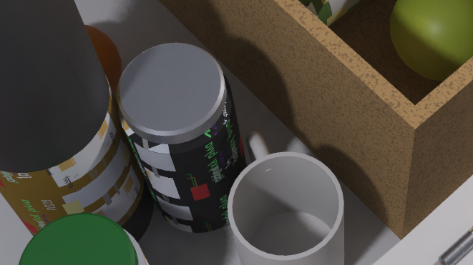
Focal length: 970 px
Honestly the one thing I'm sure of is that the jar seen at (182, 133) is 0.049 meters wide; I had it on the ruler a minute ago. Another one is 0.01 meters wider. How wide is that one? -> 0.059 meters
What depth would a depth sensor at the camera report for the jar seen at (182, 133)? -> 0.411 meters
